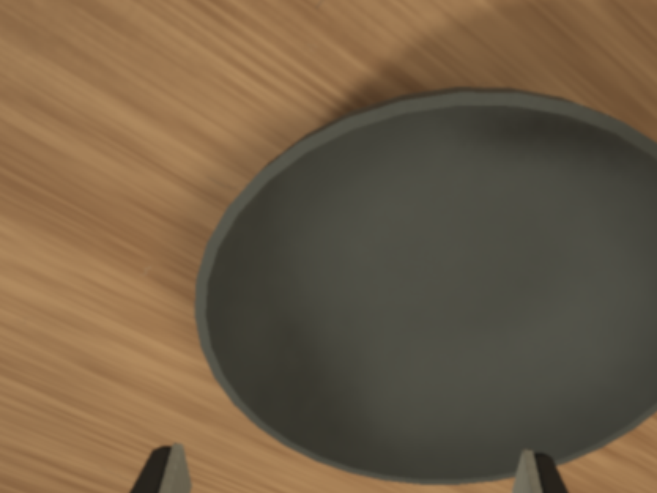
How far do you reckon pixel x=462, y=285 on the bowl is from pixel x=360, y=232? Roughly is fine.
0.04 meters
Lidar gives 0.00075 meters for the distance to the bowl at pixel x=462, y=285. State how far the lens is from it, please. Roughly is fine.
About 0.22 meters, going by the photo. Is 0.00075 meters a typo?
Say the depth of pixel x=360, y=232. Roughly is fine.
0.21 meters
